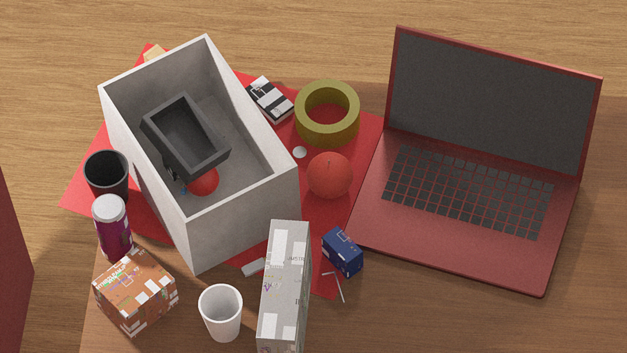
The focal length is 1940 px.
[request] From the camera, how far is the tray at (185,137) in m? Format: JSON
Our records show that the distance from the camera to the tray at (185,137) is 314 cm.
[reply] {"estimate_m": 3.14}
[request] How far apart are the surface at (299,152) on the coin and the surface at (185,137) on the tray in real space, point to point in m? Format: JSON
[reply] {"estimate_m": 0.2}
